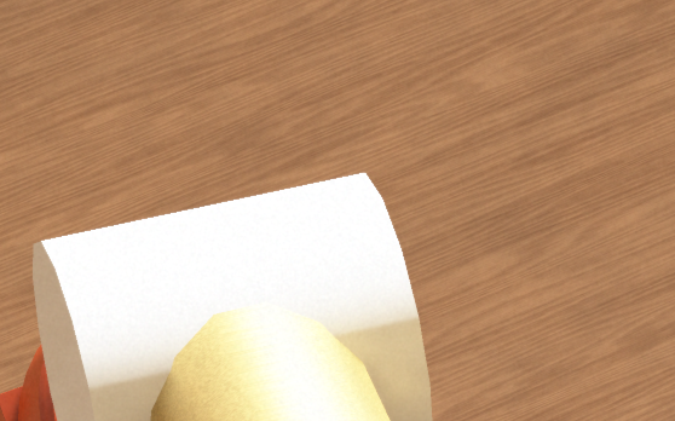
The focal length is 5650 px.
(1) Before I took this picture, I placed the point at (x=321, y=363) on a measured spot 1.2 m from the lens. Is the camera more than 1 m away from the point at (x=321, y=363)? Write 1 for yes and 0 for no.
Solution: 1
